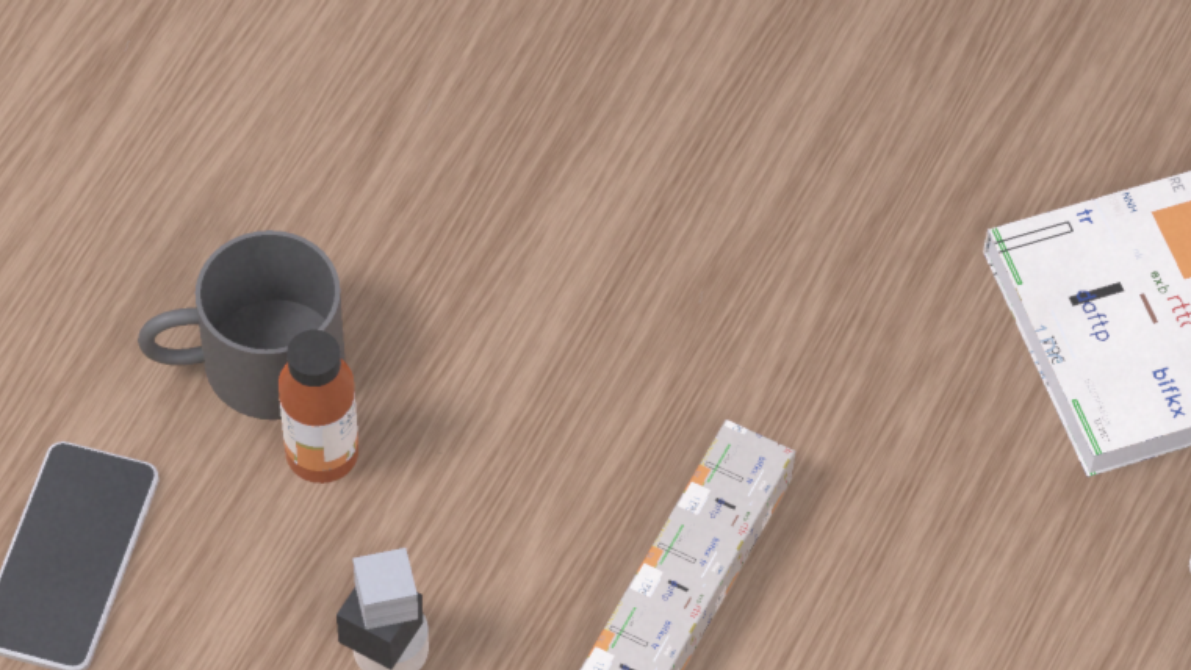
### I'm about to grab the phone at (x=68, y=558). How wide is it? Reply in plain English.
Close to 7 cm.

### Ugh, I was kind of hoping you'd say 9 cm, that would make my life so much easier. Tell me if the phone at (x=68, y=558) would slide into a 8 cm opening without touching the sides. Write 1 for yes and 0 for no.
1

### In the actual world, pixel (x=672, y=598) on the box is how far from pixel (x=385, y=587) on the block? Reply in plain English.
Somewhere around 17 cm.

